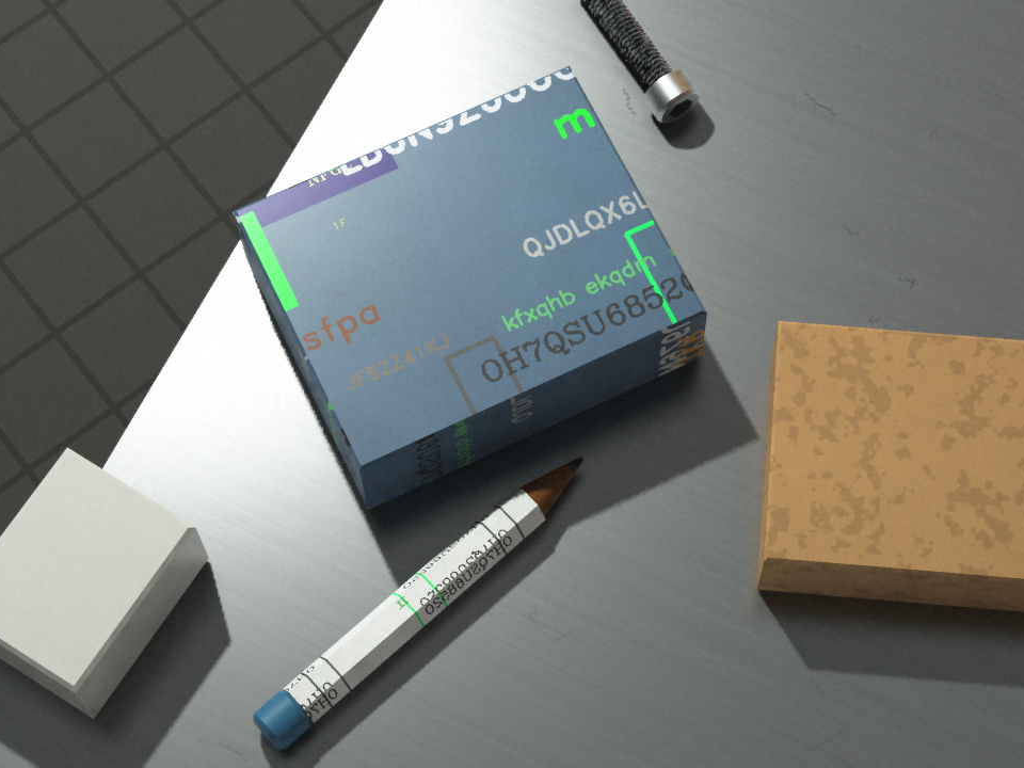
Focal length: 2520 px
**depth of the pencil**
56.5 centimetres

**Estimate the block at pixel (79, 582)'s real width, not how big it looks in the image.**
4 centimetres

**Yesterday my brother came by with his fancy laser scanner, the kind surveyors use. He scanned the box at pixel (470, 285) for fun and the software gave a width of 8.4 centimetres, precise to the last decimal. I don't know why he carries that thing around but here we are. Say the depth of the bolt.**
58.6 centimetres

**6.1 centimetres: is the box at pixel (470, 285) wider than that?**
yes

